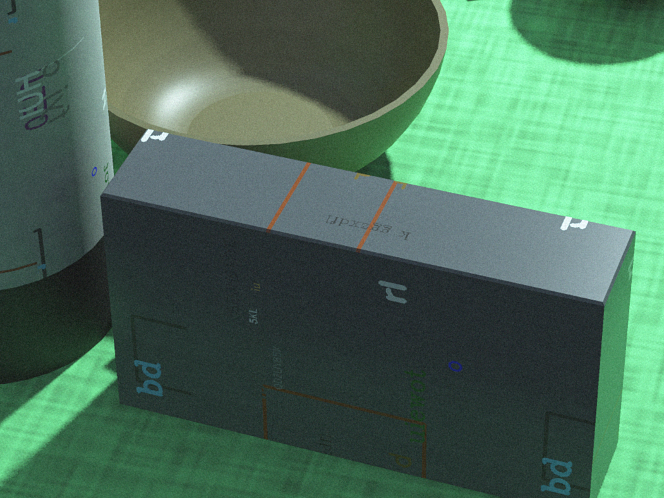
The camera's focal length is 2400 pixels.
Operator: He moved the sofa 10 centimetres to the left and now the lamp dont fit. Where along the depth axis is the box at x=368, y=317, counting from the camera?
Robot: Approx. 71.8 centimetres.
